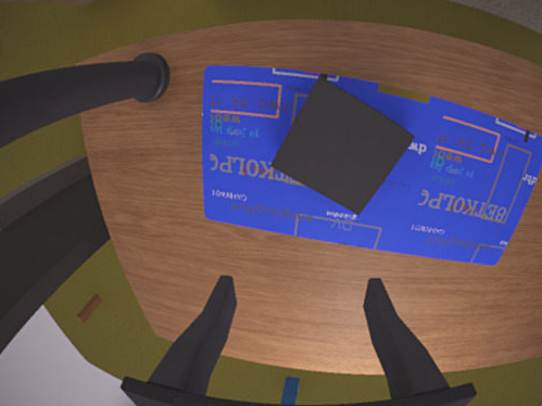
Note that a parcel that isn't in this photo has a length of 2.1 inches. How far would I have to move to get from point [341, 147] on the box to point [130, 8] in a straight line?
54.7 inches
